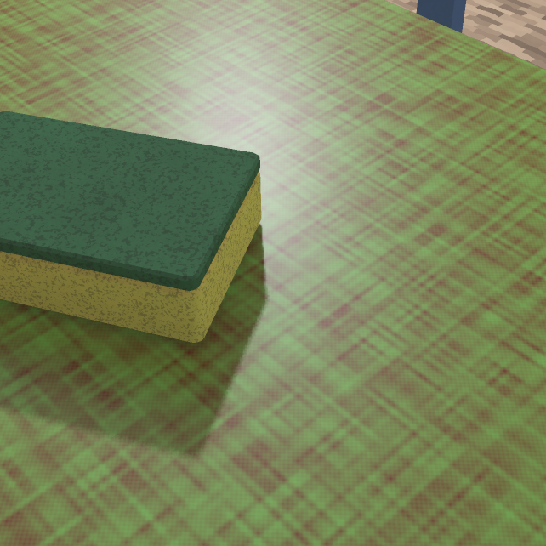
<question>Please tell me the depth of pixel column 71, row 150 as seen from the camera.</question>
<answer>331 millimeters</answer>
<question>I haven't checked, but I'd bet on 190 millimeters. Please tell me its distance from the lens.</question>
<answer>331 millimeters</answer>
